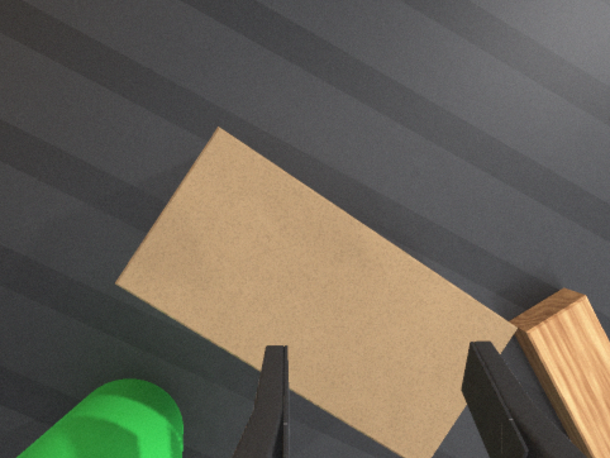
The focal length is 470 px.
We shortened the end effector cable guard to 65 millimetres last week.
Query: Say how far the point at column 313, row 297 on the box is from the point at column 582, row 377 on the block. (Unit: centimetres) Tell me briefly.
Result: Estimated: 15.9 cm.
